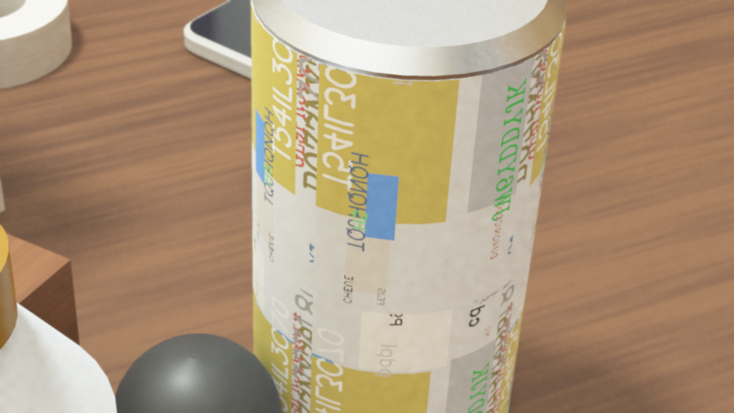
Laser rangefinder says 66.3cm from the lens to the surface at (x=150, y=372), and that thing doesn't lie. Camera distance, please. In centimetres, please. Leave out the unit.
66.3
